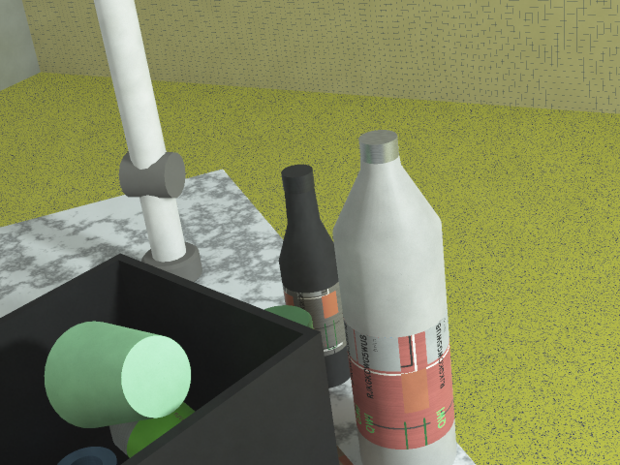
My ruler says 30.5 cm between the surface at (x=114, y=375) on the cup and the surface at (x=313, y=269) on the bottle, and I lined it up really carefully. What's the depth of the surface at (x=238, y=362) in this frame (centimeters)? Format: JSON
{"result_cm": 96.3}
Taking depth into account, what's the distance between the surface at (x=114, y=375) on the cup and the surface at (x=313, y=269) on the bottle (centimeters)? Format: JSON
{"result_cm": 30.5}
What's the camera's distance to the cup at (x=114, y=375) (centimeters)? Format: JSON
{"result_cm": 80.3}
